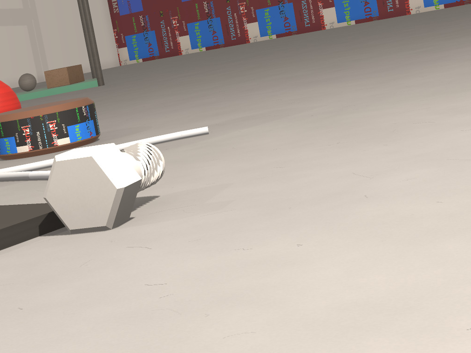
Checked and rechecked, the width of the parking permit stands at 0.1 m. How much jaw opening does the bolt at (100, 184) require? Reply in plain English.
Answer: The span of the bolt at (100, 184) from edge to edge is 0.032 m.
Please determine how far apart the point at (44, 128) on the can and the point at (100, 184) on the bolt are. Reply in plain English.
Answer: The point at (44, 128) on the can and the point at (100, 184) on the bolt are 0.377 m apart.
